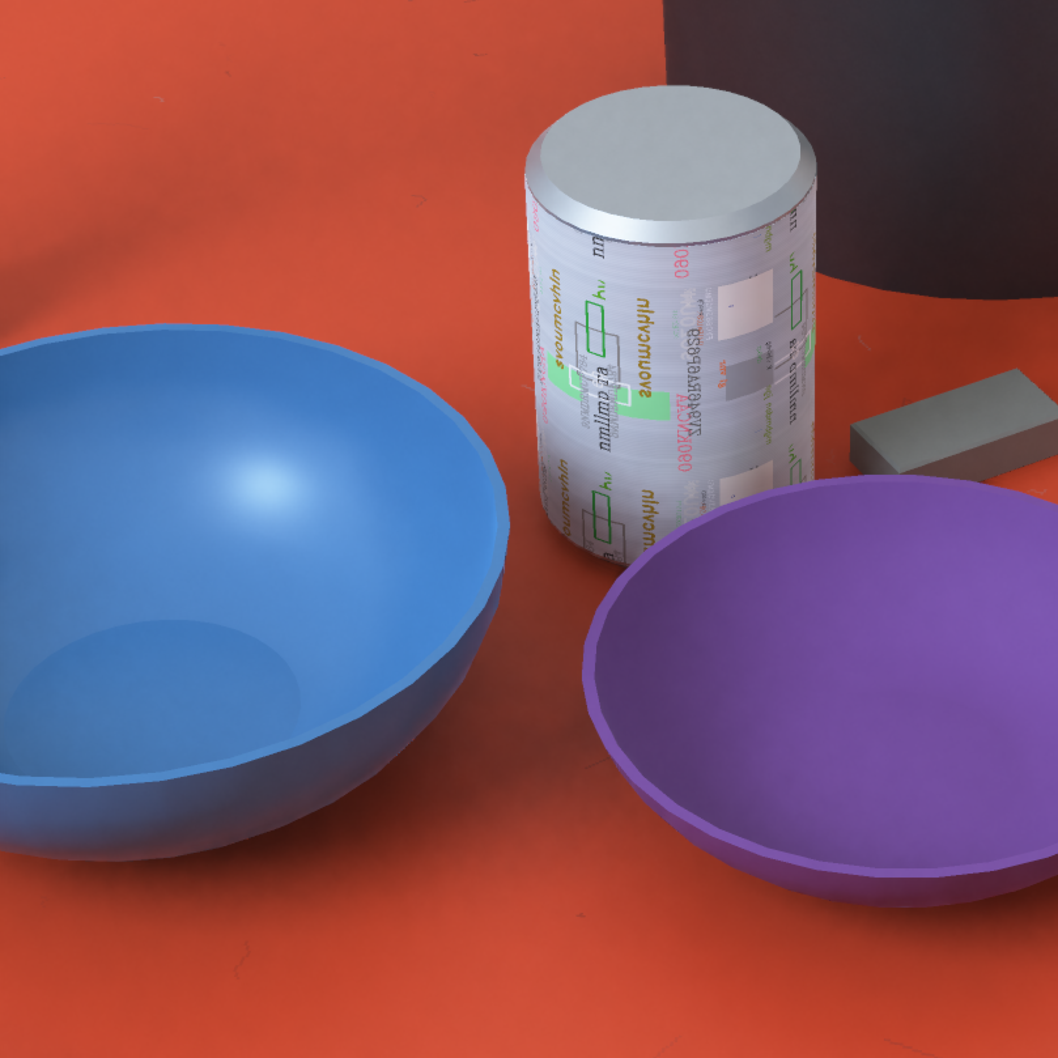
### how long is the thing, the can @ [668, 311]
My estimate is 11.4 cm.

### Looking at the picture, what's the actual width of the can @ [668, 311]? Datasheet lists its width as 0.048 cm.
About 7.2 cm, going by the photo. Is 0.048 cm a typo?

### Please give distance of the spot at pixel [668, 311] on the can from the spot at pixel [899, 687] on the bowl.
~11.1 cm

